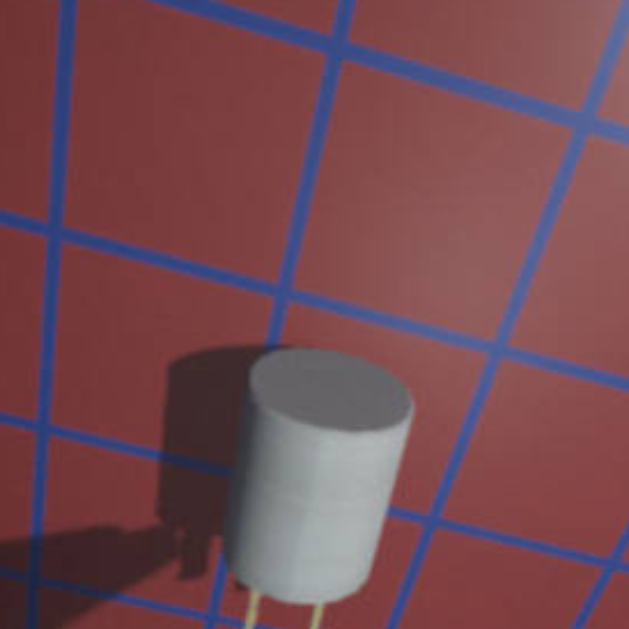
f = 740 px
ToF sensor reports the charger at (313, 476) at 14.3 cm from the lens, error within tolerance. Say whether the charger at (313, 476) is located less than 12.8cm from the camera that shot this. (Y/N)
N

